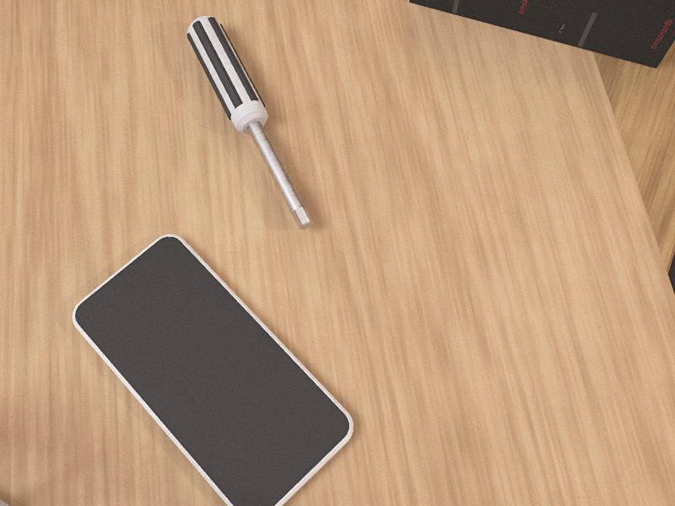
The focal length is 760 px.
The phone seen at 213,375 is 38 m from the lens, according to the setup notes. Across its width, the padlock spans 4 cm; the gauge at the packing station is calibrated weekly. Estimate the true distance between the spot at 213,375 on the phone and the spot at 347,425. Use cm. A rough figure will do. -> Just about 7 cm.
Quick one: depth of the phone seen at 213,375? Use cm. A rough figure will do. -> That 38 m doesn't fit this picture. I'd estimate 38 cm.
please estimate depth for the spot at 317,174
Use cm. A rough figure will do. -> Depth: 43 cm.
